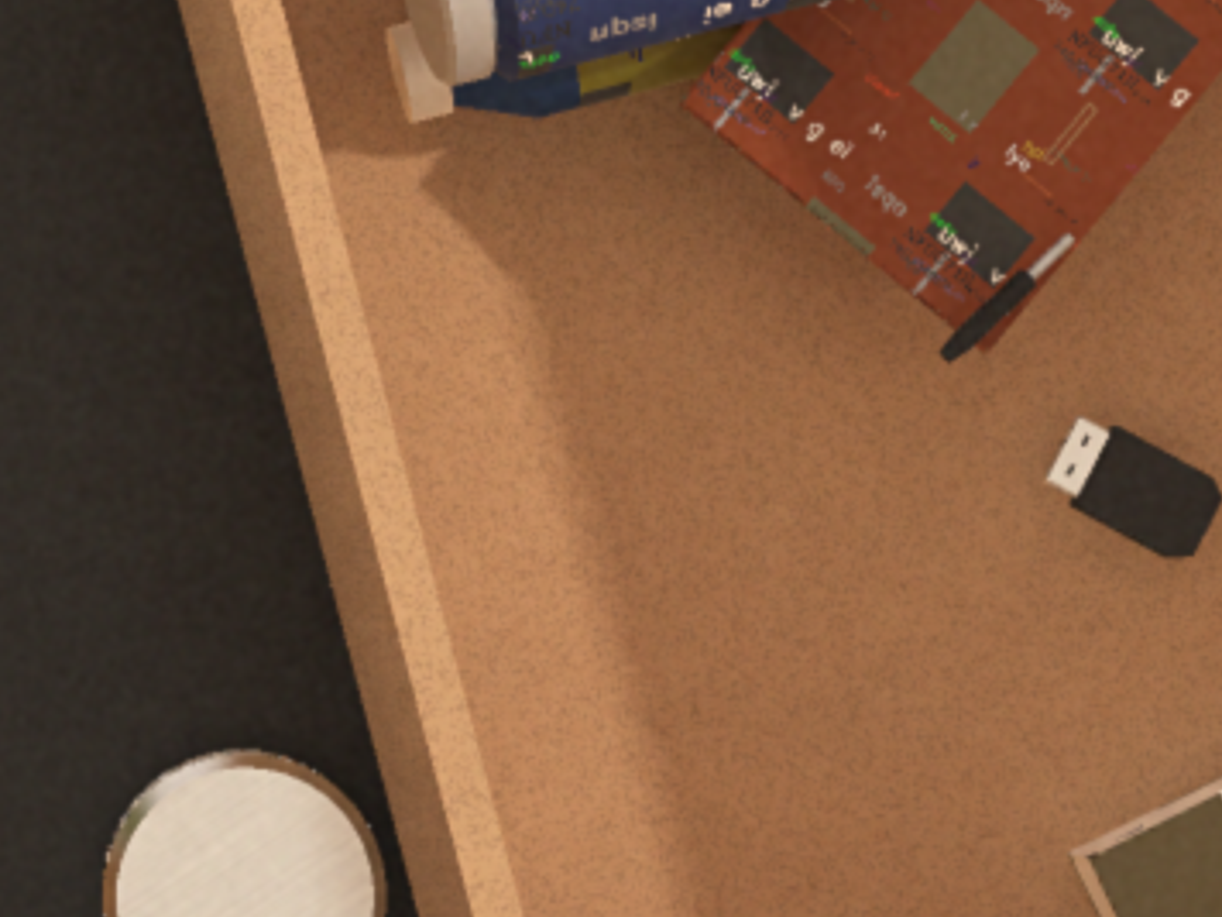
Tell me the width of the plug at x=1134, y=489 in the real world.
Measured across, the plug at x=1134, y=489 comes to 2.8 centimetres.
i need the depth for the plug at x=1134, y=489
In camera coordinates, the plug at x=1134, y=489 has a depth of 118.6 centimetres.
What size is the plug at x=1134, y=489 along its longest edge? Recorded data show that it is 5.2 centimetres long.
Along its longest axis, the plug at x=1134, y=489 measures 5.2 centimetres.
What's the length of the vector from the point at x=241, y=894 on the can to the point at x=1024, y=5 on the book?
The Euclidean distance from the point at x=241, y=894 on the can to the point at x=1024, y=5 on the book measures 35.3 centimetres.
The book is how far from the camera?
The z-distance from the camera to the book is 113.9 centimetres.
